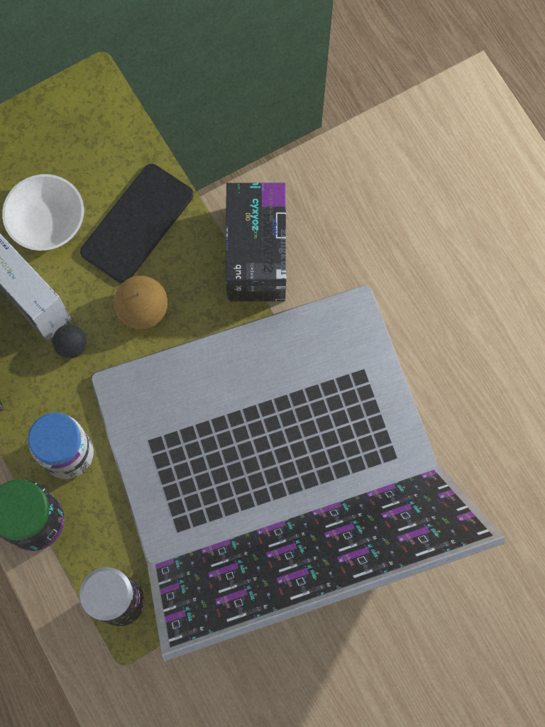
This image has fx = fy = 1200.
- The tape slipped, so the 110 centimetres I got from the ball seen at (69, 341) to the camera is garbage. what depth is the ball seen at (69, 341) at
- 137 centimetres
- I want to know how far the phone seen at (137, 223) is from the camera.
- 144 centimetres
